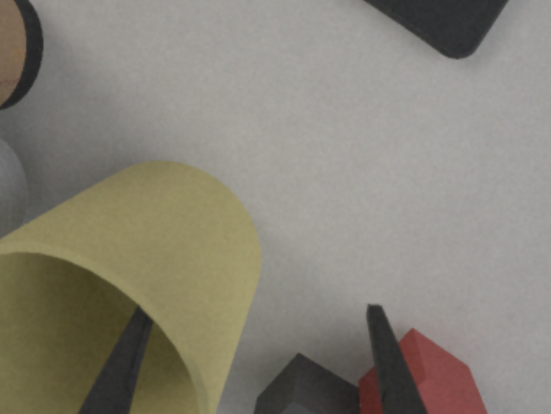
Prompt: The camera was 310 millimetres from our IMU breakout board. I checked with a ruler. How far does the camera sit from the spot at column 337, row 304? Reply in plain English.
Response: The depth is 223 millimetres.

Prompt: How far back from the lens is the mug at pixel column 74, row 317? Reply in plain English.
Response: Its depth is about 202 millimetres.

